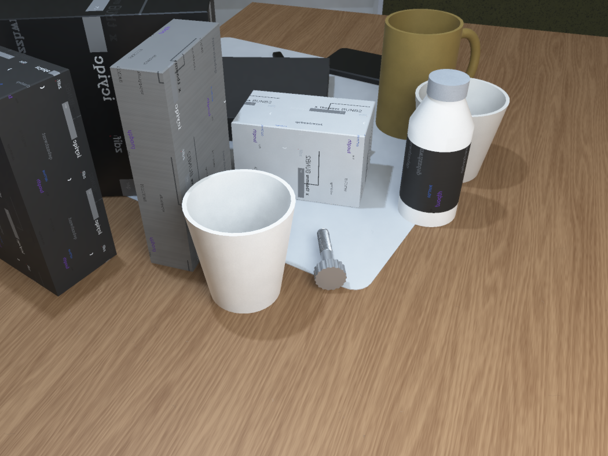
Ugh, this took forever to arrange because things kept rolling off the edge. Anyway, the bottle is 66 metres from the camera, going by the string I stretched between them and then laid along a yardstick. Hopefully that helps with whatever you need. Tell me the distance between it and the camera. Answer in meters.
I think there's been a mix-up: it looks like 0.448 metres, not 66 metres.
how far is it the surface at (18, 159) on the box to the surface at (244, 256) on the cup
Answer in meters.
0.159 metres
